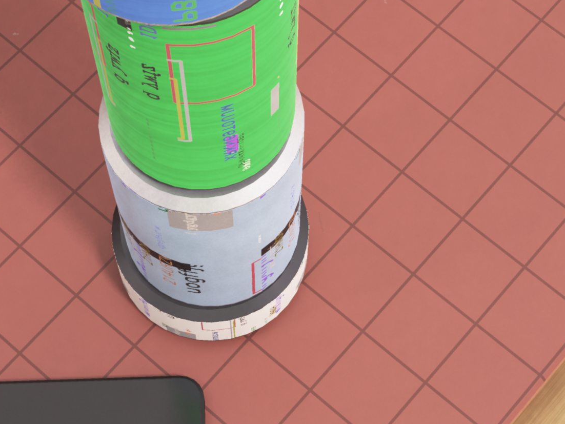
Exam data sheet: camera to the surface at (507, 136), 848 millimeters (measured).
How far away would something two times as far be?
1696 millimeters

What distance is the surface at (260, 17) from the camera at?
509 millimeters

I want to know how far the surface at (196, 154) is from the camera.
593 millimeters

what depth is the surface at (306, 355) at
796 millimeters

